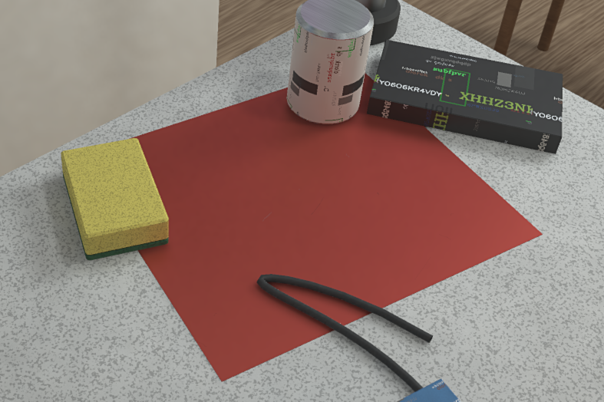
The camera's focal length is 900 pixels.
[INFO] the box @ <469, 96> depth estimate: 90.9 centimetres.
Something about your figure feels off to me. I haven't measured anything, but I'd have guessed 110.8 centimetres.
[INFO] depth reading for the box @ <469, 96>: 90.9 centimetres.
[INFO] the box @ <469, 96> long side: 18.5 centimetres.
